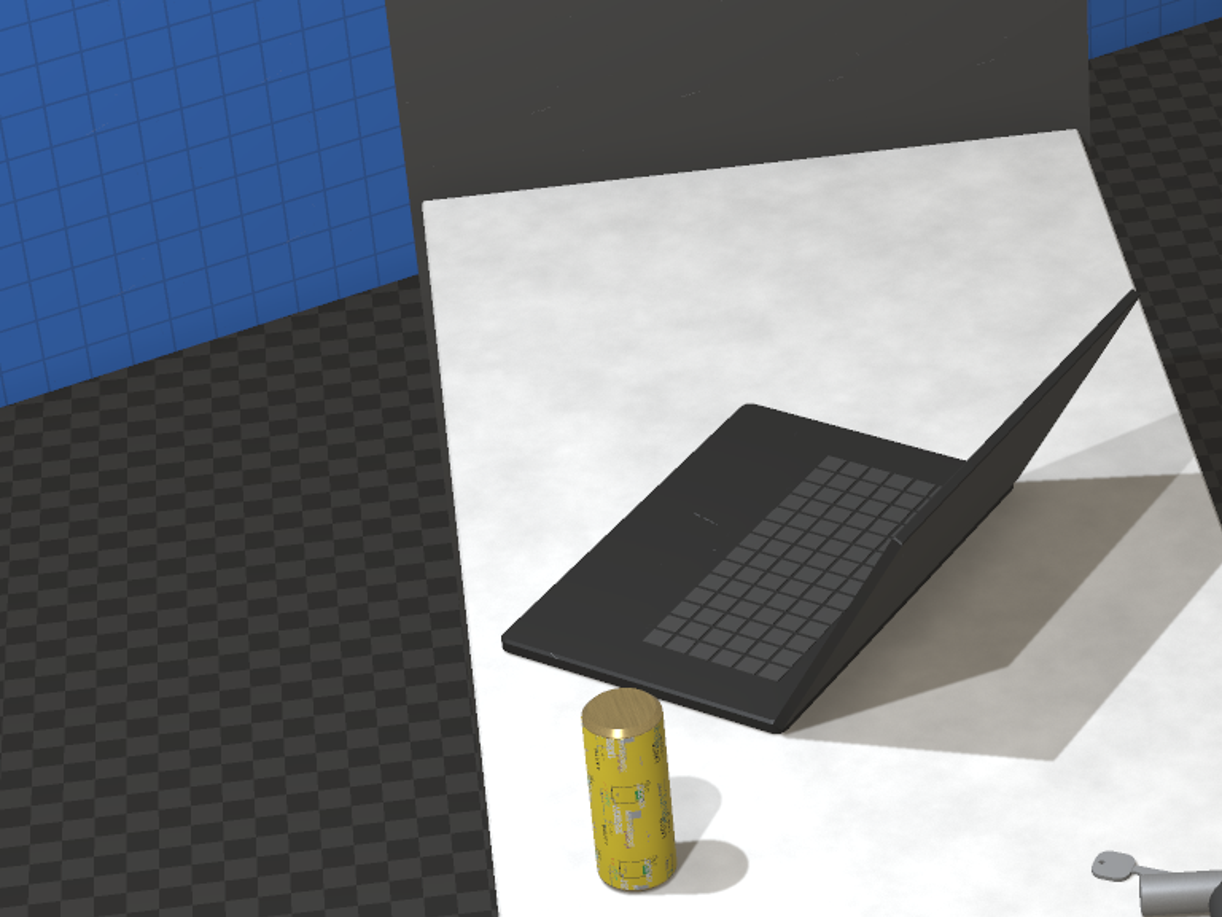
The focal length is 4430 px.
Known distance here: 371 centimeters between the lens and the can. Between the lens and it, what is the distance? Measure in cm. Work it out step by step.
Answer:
Distance ≈ 371.0 cm (as stated)
There's nothing to calculate: the depth is 371.0 cm.
